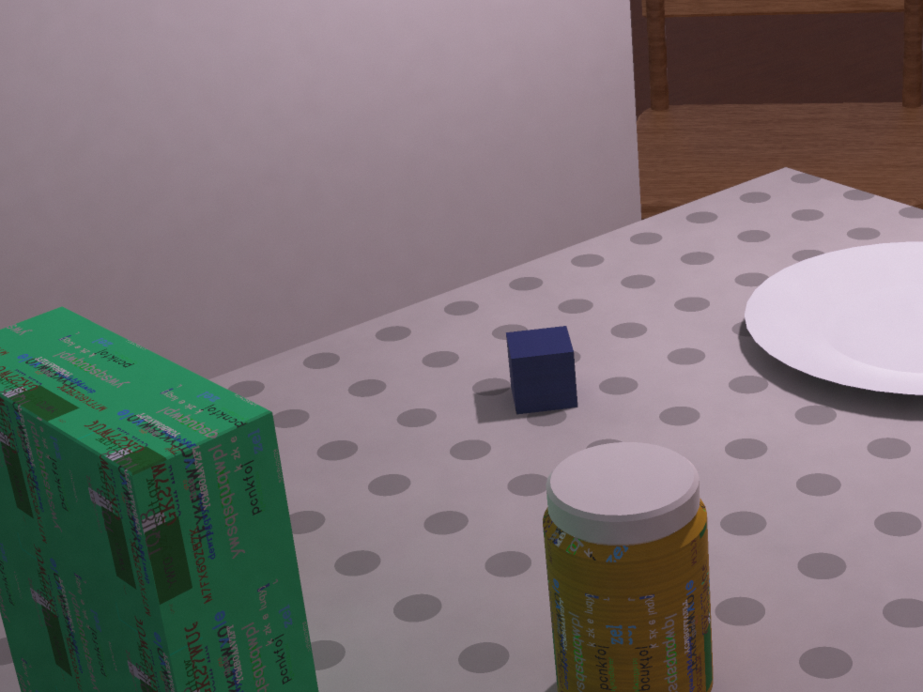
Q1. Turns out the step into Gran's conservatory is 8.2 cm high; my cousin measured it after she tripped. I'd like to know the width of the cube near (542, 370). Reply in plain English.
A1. 3.9 cm wide.

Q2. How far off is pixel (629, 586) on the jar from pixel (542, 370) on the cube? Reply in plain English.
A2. Around 32.6 cm, point to point.

